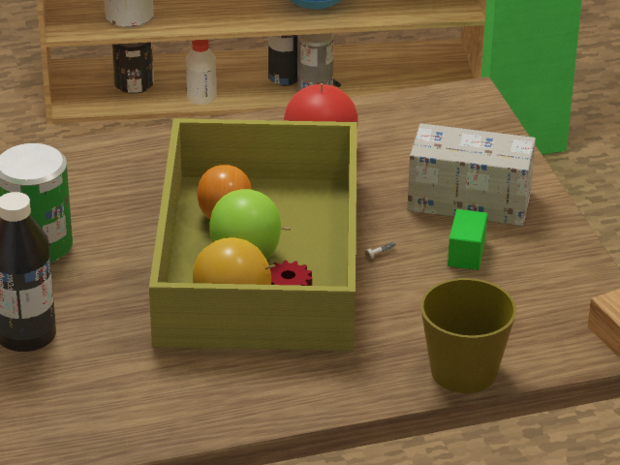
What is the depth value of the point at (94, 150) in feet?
7.5
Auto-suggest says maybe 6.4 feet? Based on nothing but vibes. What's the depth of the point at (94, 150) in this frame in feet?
7.5
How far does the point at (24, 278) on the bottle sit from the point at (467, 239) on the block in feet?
1.5
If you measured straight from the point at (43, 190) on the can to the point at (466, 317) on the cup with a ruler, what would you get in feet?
1.5
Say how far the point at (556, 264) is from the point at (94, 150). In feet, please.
1.8
